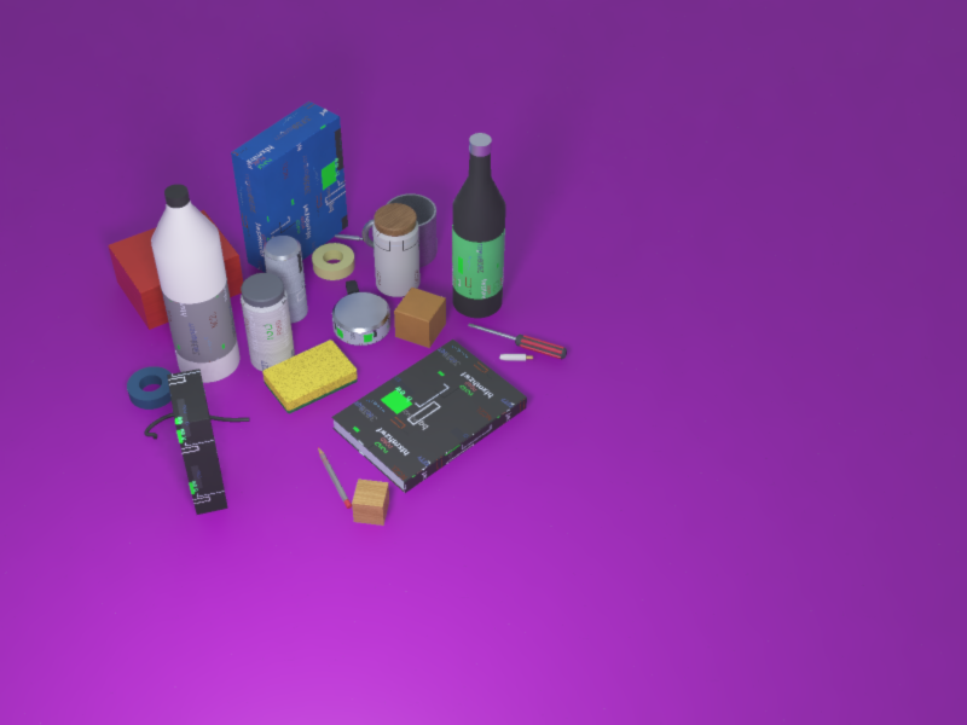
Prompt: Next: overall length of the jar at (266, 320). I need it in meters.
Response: ~0.14 m

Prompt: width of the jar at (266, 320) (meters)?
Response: ~0.06 m

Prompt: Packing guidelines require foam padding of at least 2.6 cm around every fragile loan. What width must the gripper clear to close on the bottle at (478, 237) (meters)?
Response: ~0.07 m

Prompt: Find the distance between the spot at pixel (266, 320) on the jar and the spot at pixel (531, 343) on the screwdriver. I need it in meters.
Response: ~0.38 m

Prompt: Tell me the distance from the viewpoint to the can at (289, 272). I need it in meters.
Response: ~1.86 m

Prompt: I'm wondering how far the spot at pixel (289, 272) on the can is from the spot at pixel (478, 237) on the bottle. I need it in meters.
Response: ~0.28 m

